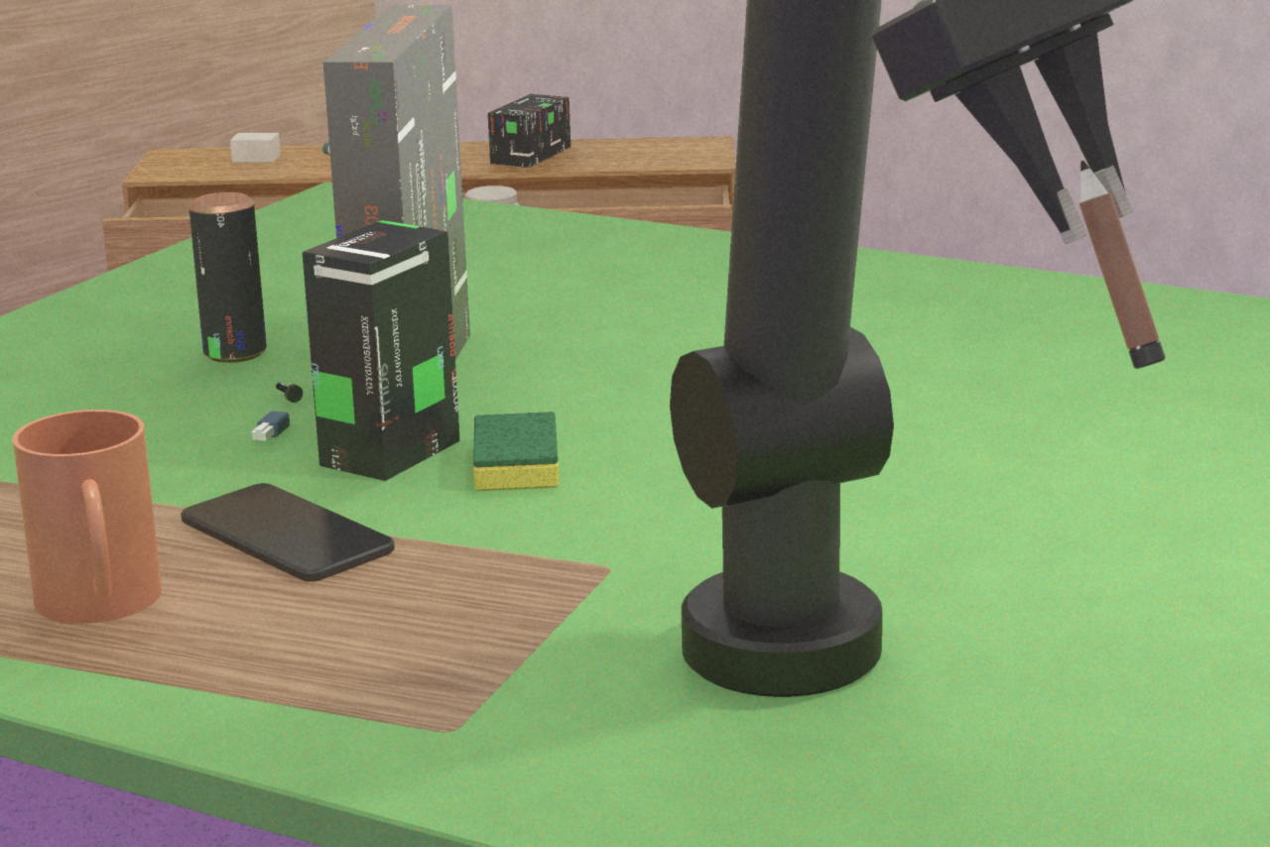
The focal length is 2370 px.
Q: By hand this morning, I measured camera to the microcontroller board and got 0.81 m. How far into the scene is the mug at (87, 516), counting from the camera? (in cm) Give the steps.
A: Real size ≈ 8.0 cm
Endpoints: (23, 523), (152, 509)
Size in pixels = √((152 − 23)² + (523 − 509)²) = 130 px
Distance from the camera = focal length × real size / size in pixels = 2370 × 8.0 / 130 = 145.8 cm
